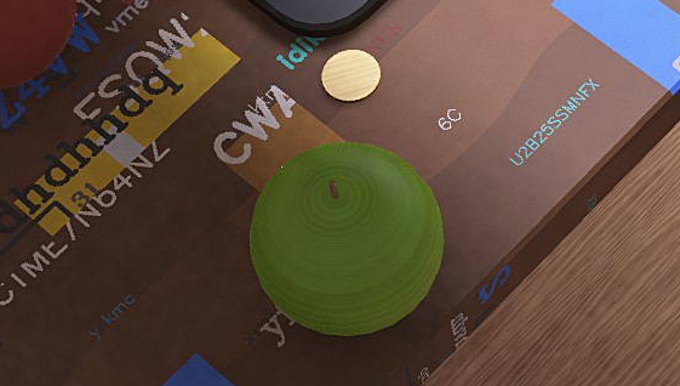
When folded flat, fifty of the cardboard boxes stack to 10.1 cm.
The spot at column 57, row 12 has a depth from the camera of 99.4 cm.
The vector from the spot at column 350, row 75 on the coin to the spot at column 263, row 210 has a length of 10.8 cm.
